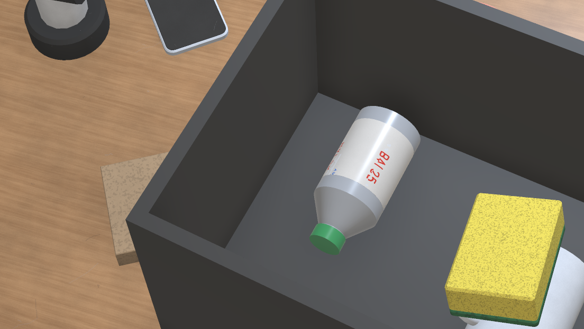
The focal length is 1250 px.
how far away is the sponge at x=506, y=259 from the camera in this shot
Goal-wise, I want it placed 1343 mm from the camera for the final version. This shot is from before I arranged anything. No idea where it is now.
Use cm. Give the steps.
True size ≈ 7.6 cm
Opposite edges: (459, 244), (553, 271)
Size in the image = sqrt((553 - 459)^2 + (271 - 244)^2) = 98 px
Depth = focal length * true size / size in the image = 1250 * 7.6 / 98 = 96.9 cm
